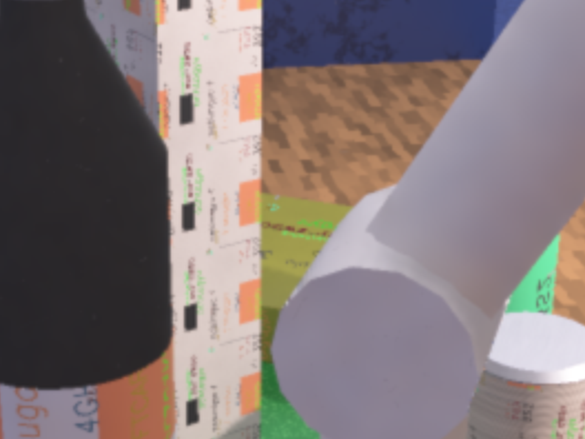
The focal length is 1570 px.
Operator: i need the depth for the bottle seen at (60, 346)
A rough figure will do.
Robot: ~0.59 meters
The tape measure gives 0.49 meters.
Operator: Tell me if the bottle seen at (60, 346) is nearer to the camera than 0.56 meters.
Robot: yes
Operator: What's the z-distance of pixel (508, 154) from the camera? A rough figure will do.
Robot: ~0.45 meters
